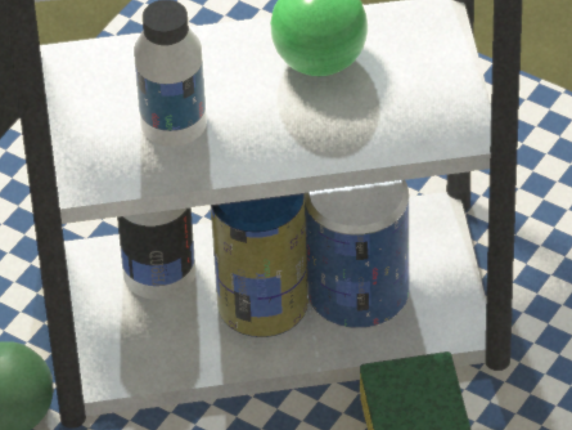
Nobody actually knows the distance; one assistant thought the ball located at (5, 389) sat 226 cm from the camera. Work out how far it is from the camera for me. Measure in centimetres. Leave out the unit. 218
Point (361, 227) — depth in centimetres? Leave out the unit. 218
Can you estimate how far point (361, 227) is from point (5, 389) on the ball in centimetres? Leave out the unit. 27
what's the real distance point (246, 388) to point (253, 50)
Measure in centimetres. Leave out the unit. 25
